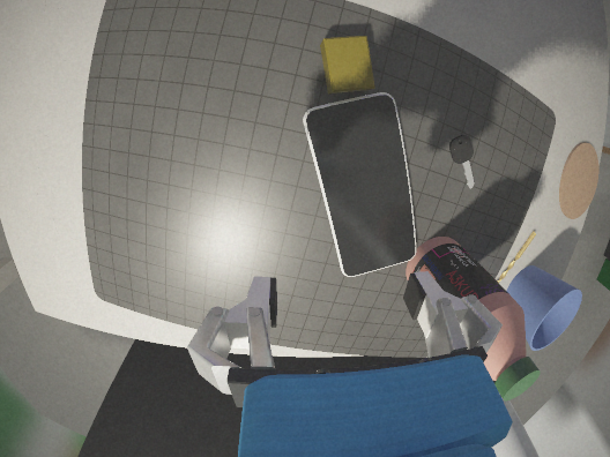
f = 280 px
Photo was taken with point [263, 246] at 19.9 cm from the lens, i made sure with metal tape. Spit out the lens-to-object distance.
19.9 cm.
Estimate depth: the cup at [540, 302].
Approx. 18.3 cm.
